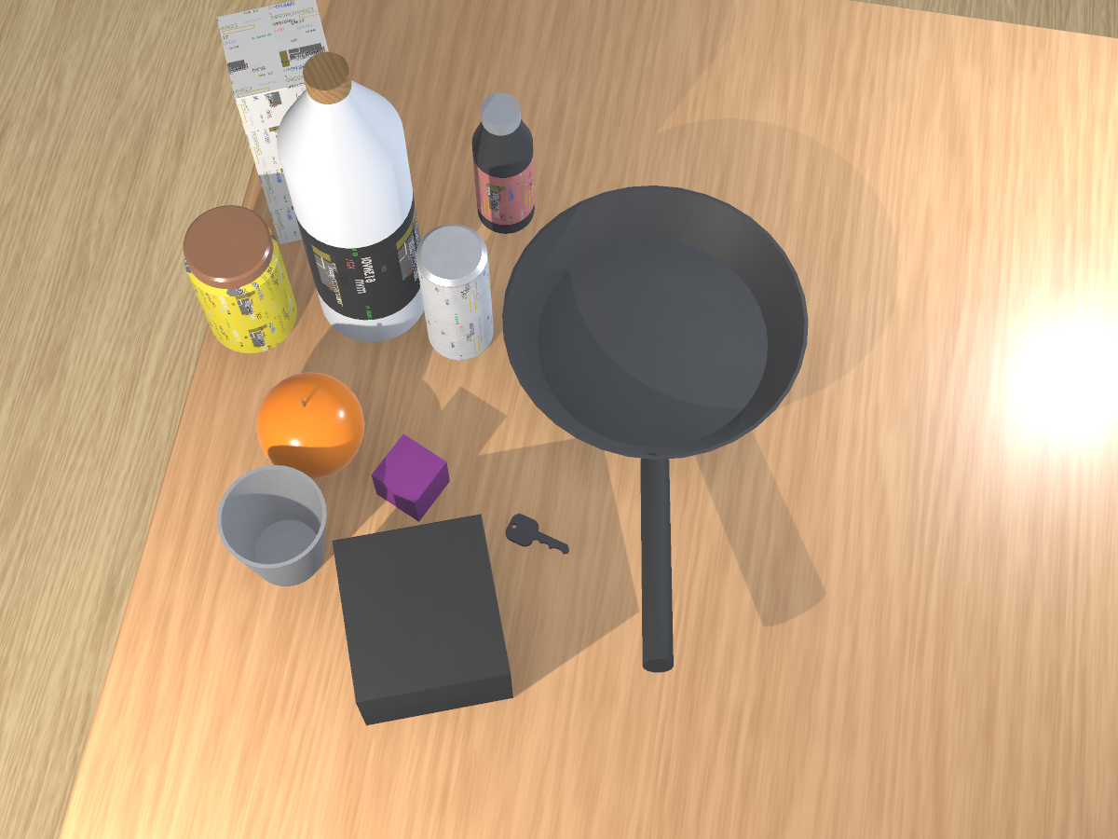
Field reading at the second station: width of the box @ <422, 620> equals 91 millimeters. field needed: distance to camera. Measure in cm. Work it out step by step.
Physical size = 9.1 cm (as stated)
Endpoints: (346, 633), (497, 606)
Apparent size = √((497 − 346)² + (633 − 606)²) = 153 px
Focal length ≈ 1680 px
Distance from the camera = focal length × physical size ÷ apparent size = 1680 × 9.1 ÷ 153 = 99.9 cm
